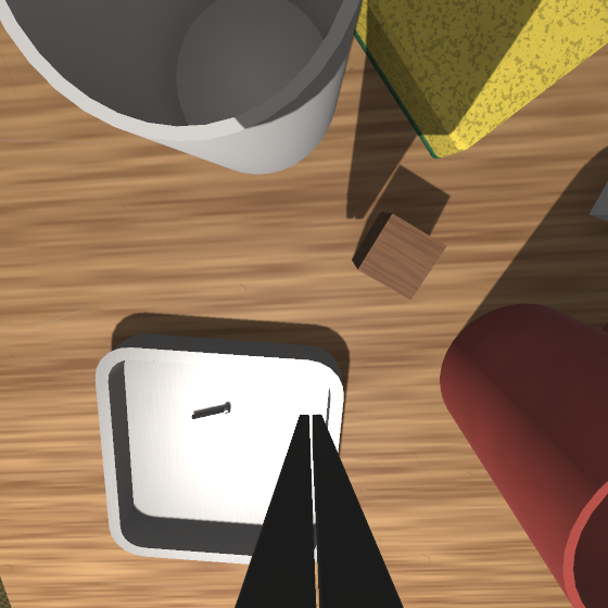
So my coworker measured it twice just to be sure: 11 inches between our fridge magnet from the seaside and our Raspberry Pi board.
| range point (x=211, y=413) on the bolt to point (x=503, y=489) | 6 inches |
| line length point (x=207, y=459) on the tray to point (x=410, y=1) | 9.8 inches |
